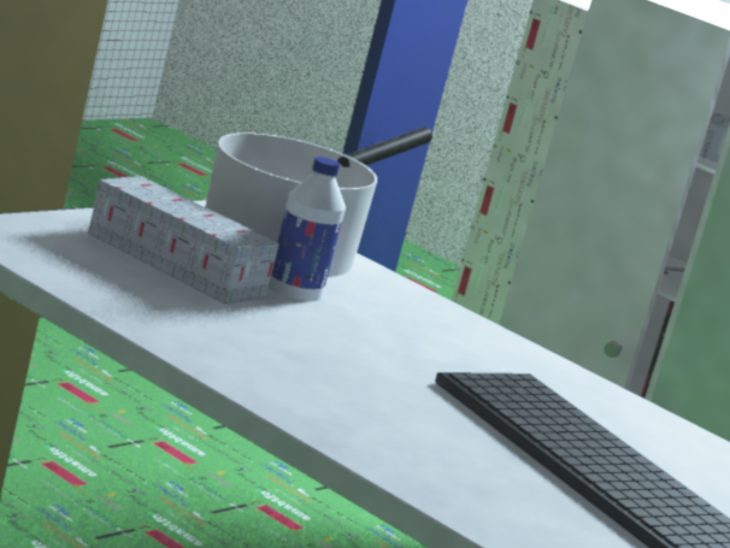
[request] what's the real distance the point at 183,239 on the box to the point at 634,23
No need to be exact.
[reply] 1.2 metres
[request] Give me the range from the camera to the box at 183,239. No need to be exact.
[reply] 2.5 metres
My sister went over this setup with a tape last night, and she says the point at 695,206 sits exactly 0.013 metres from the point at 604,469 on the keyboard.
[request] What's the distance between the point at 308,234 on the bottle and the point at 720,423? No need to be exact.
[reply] 1 metre
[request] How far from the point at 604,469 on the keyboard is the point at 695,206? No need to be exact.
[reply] Roughly 1.5 metres. The 0.013 metres figure must have the wrong number or unit.
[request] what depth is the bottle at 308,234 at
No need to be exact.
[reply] 2.5 metres
